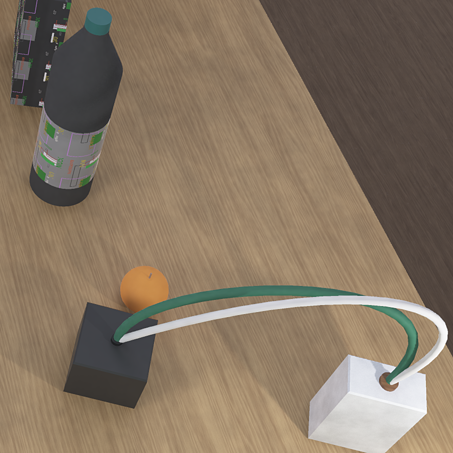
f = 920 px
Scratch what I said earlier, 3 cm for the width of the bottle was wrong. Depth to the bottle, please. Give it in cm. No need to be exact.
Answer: The bottle sits about 114 cm away.
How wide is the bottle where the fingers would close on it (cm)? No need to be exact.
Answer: My estimate is 9 cm.
